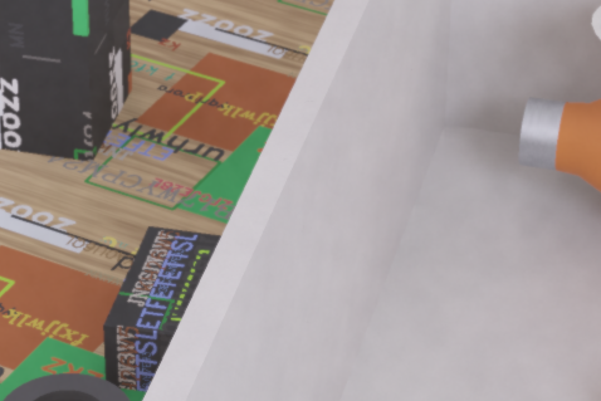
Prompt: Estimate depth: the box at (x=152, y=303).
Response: 104.2 centimeters.

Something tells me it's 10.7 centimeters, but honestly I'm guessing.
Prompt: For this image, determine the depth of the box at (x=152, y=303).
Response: 104.2 centimeters.

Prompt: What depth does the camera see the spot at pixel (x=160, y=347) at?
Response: 103.1 centimeters.

